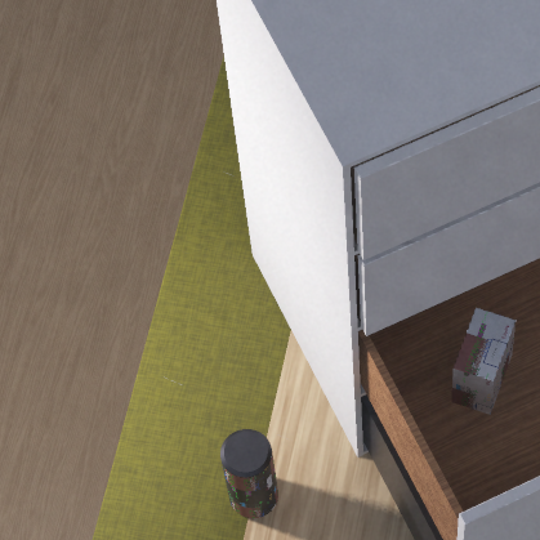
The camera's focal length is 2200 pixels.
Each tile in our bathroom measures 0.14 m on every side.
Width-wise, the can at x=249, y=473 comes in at 0.05 m.
